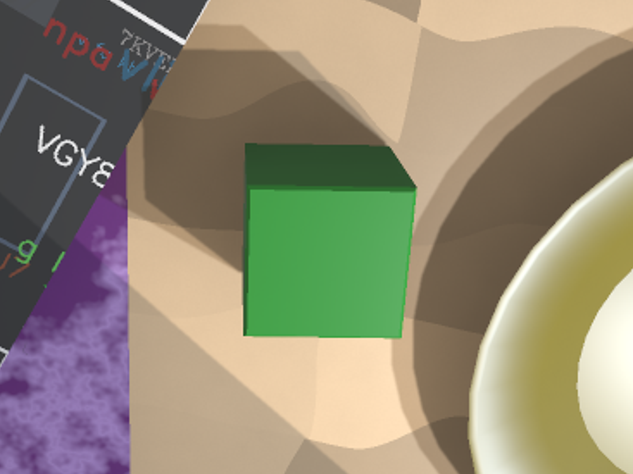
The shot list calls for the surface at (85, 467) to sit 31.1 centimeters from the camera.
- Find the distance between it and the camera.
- about 28.1 centimeters
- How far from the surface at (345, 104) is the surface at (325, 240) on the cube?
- about 5.1 centimeters
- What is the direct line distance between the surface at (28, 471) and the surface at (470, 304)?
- about 16.2 centimeters
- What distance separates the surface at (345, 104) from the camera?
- about 24.5 centimeters
